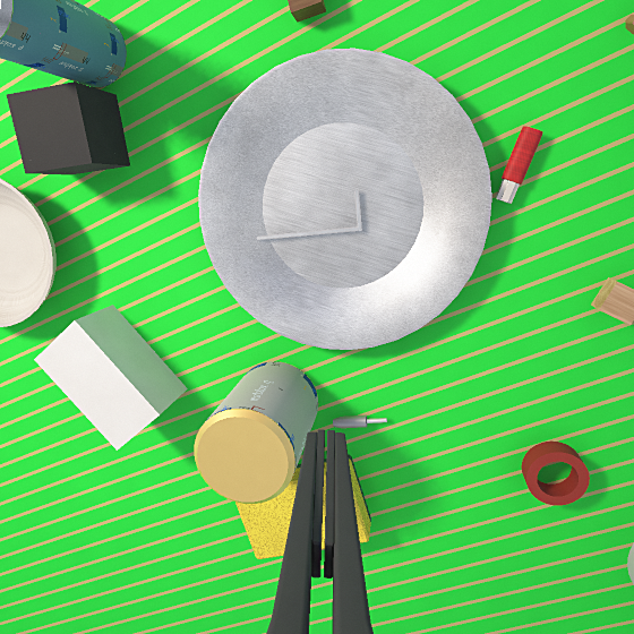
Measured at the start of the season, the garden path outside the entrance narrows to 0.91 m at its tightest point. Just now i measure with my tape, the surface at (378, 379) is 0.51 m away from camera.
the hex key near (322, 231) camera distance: 0.47 m
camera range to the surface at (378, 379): 0.51 m
